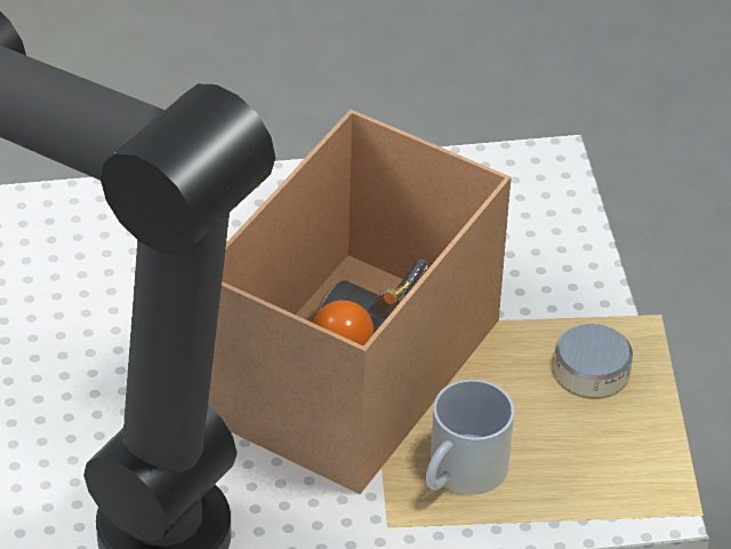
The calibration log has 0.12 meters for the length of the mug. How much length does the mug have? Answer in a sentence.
The true length of the mug, not its pixel size, is 0.12 meters.
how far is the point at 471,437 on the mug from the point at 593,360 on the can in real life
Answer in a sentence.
Taking depth into account, the point at 593,360 on the can and the point at 471,437 on the mug are 0.22 meters apart.
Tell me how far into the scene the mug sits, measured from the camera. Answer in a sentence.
The mug sits 2.67 meters from the camera.
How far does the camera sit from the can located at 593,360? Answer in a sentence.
The depth at the can located at 593,360 is 2.83 meters.
